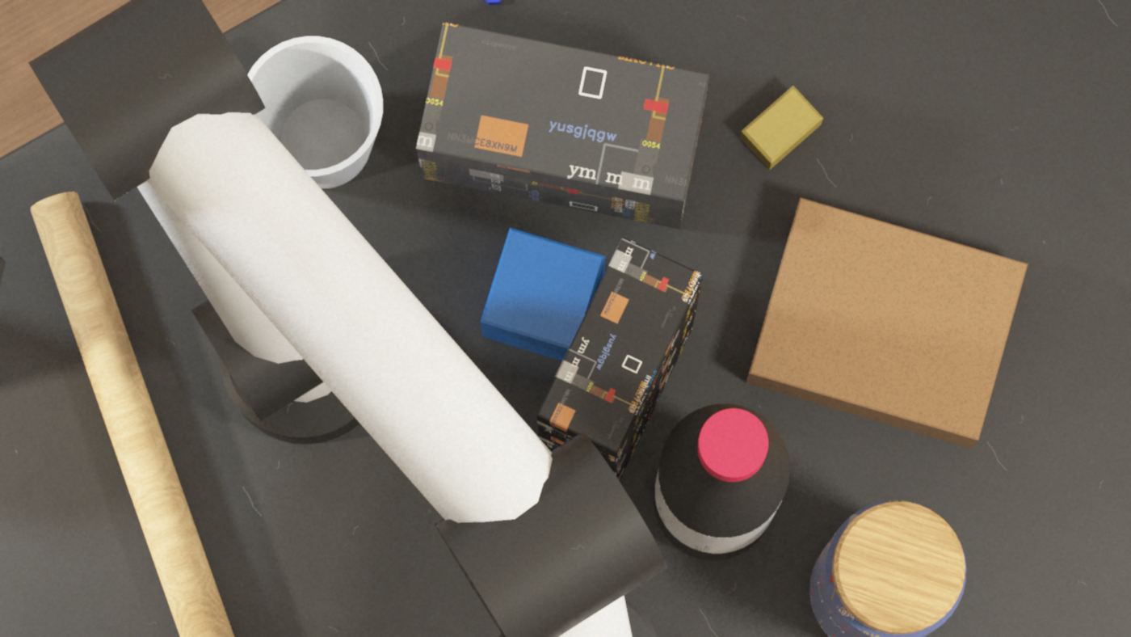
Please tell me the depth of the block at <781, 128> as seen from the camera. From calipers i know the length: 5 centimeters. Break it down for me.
True span ≈ 5.0 cm (as stated)
Opposite edges: (753, 151), (809, 103)
Apparent span = √((809 − 753)² + (151 − 103)²) = 74 px
Focal length ≈ 3450 px
Depth = focal length × true span ÷ apparent span = 3450 × 5.0 ÷ 74 = 233.1 cm
